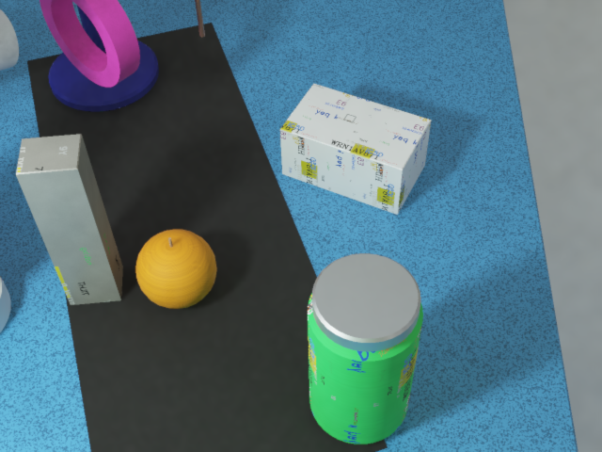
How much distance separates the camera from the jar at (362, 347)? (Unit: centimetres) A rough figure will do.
54 centimetres
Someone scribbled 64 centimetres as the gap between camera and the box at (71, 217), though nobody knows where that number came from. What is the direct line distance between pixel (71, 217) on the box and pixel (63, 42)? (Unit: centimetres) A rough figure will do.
21 centimetres
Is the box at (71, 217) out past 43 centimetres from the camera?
yes
